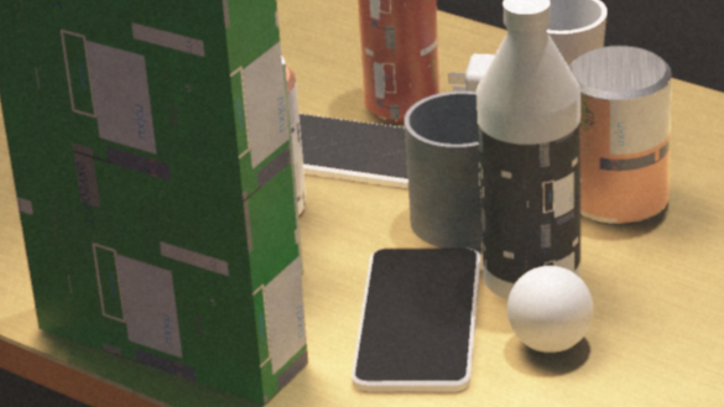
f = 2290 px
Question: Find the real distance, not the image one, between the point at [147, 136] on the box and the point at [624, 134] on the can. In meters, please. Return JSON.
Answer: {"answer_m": 0.36}

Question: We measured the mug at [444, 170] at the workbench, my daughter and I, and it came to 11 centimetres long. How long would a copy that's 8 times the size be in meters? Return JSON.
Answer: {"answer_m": 0.88}

